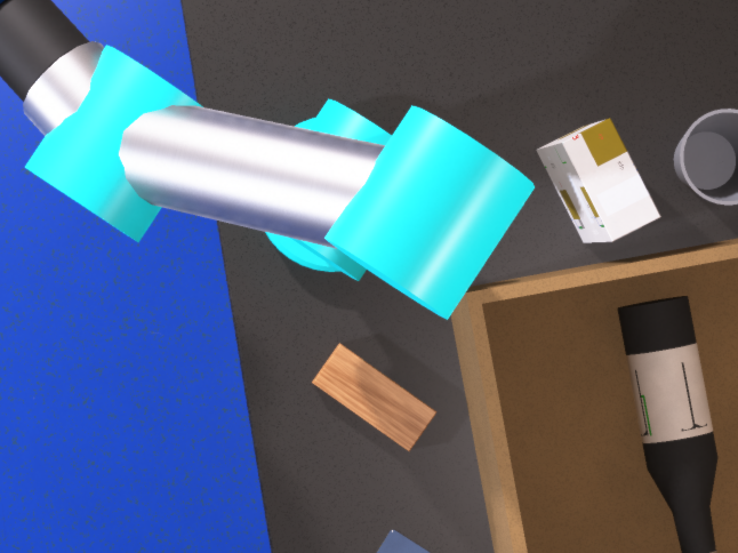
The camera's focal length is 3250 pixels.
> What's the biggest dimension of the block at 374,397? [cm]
Probably 10 centimeters.
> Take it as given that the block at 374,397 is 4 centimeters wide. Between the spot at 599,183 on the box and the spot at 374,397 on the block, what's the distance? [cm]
29 centimeters
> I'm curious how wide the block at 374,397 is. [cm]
4 centimeters
